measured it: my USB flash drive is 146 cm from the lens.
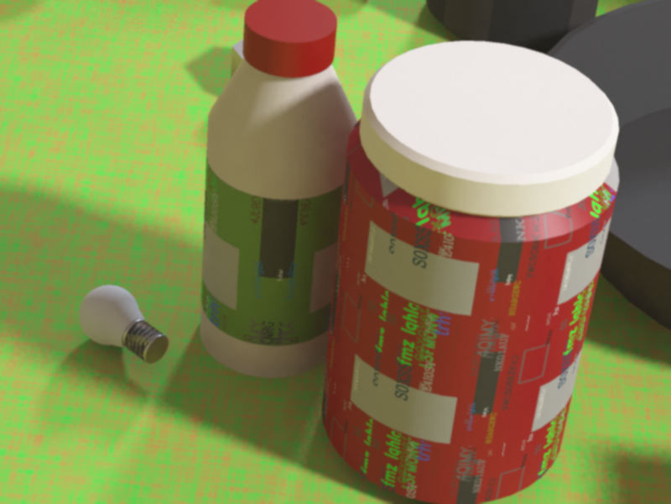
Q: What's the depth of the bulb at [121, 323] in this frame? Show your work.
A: Physical size ~ 1.7 cm
Edge pixels: (106, 344), (139, 311)
Size in pixels = sqrt((139 - 106)**2 + (344 - 311)**2) = 47 px
Focal length ~ 1690 px
Distance from the camera = focal length * physical size / size in pixels = 1690 * 1.7 / 47 = 61.1 cm
